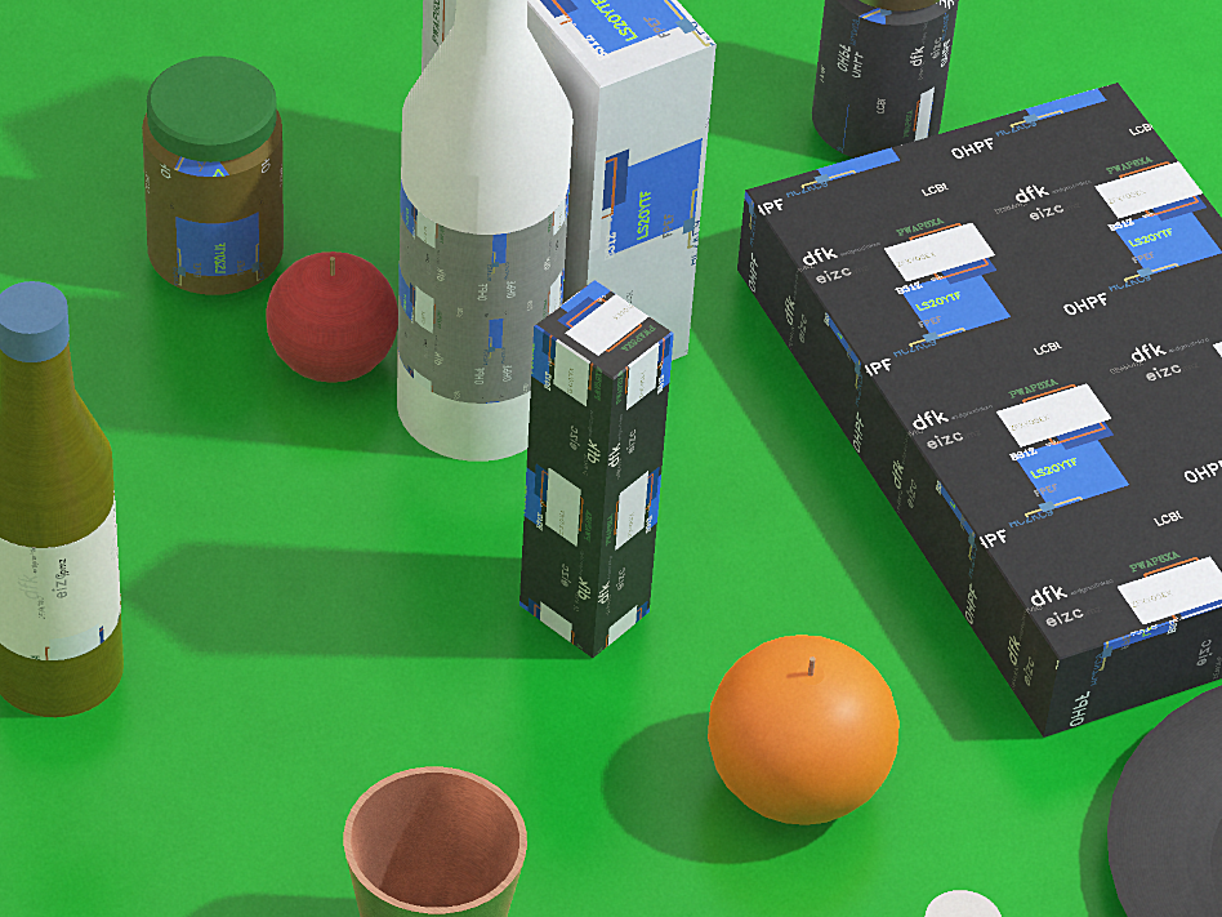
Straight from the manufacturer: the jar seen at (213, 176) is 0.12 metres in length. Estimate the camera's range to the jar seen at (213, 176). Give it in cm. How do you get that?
Real size: about 12.0 cm (from the question)
Edges: (210, 56), (216, 294)
Size in pixels = sqrt((216 - 210)^2 + (294 - 56)^2) = 238 px
Focal length: about 4270 px
Distance = focal length * real size / size in pixels = 4270 * 12.0 / 238 = 215.3 cm
